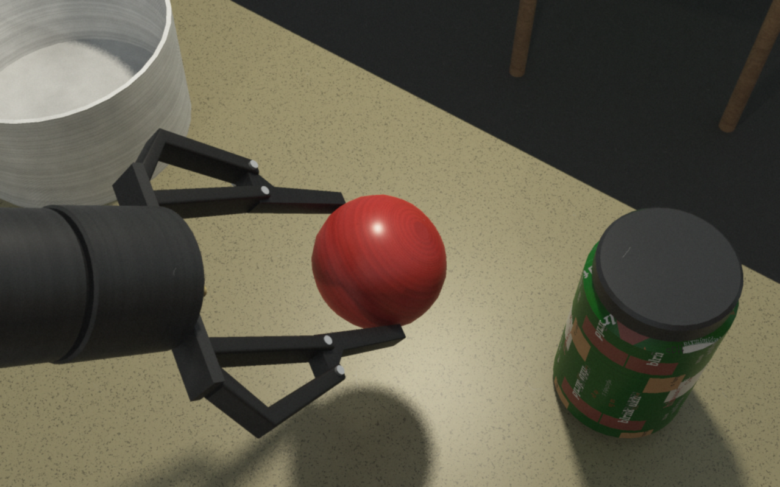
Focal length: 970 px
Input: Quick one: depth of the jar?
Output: 46.9 centimetres
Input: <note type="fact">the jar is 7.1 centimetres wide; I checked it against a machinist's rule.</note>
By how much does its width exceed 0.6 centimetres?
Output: 6.5 centimetres
